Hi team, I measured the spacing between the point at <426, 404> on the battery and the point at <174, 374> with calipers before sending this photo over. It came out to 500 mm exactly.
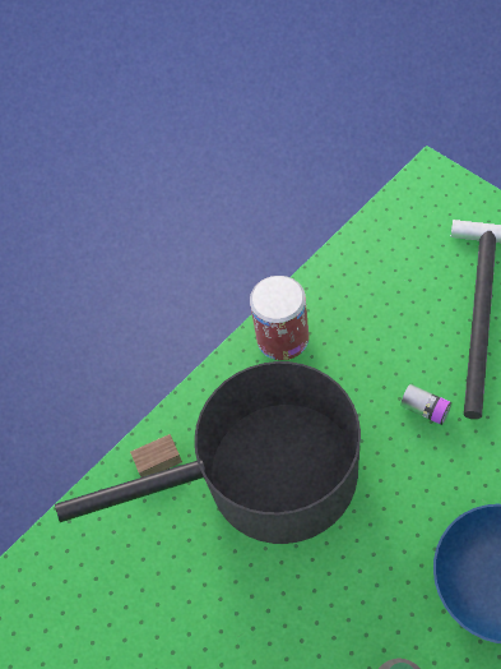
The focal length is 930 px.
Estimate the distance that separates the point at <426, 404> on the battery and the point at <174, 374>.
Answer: 500 mm
